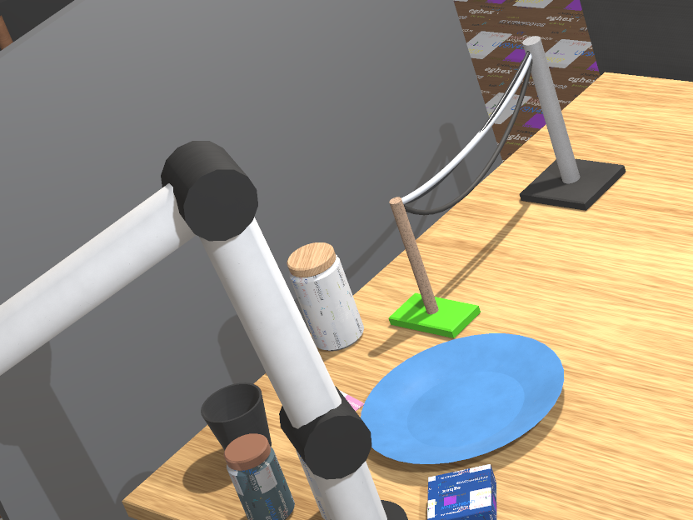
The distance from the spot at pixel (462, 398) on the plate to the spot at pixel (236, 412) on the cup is 0.3 metres.
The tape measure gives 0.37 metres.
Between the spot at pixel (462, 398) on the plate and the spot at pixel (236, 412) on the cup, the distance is 0.37 metres.
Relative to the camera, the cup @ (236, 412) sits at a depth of 3.34 metres.
